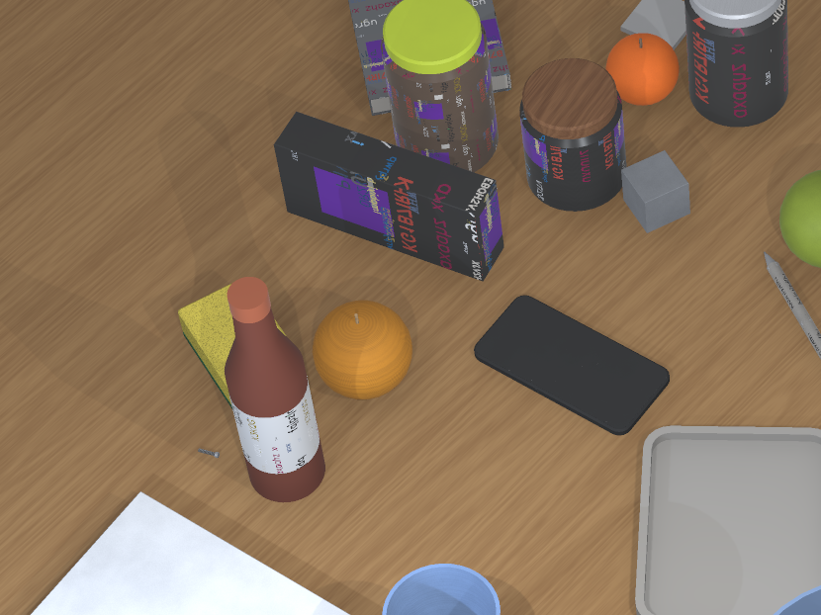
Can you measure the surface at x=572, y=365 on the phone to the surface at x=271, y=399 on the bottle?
about 0.28 m

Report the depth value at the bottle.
about 2.55 m

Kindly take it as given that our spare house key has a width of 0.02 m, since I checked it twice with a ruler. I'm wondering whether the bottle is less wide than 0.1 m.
yes

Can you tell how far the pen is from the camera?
about 2.71 m

